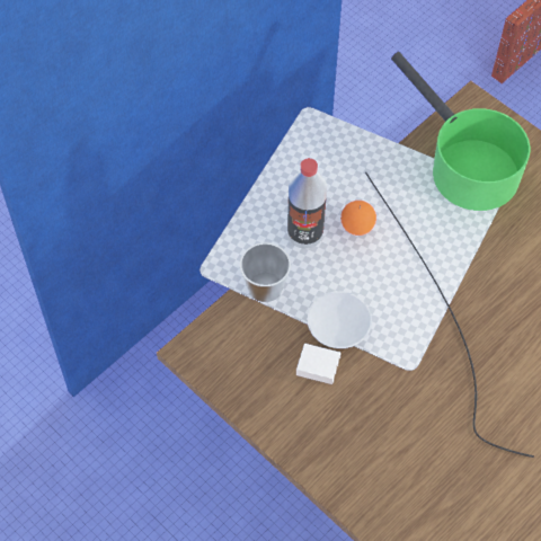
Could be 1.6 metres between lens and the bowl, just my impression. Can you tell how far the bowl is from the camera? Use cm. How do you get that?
Physical span ≈ 11.1 cm
Opposite edges: (308, 319), (371, 319)
Span in the image = 371 - 308 = 63 px
Focal length ≈ 1200 px
Distance from the camera = focal length · physical span / span in the image = 1200 · 11.1 / 63 = 211.4 cm
